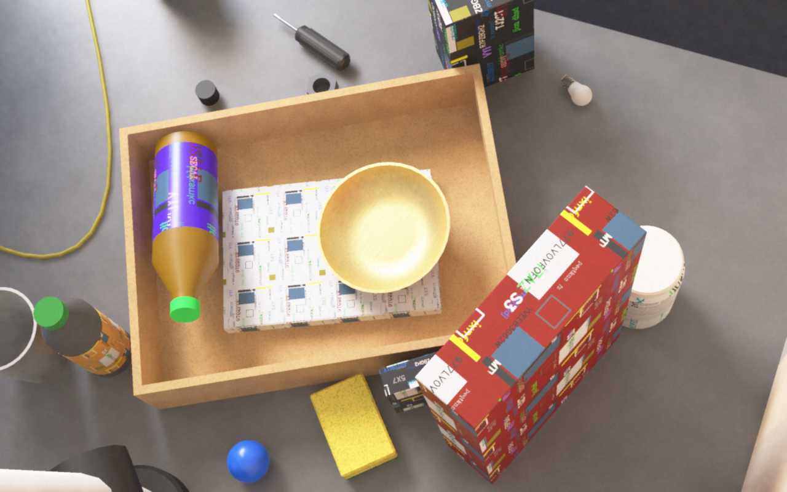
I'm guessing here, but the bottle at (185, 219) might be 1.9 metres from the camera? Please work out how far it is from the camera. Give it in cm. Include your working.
Real size: about 6.6 cm
Opposite edges: (153, 226), (217, 226)
Size in pixels = 217 - 153 = 64 px
Focal length: about 1110 px
Depth = focal length * real size / size in pixels = 1110 * 6.6 / 64 = 114.5 cm
